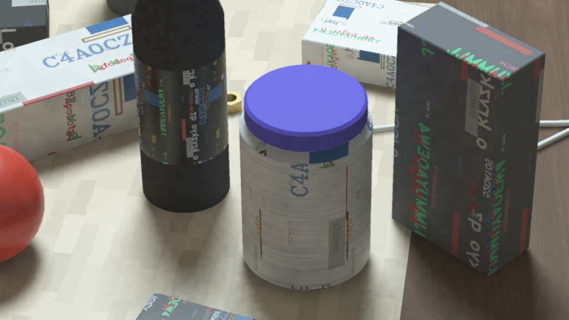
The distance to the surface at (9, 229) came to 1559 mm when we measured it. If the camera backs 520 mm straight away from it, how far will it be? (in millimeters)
2079 mm
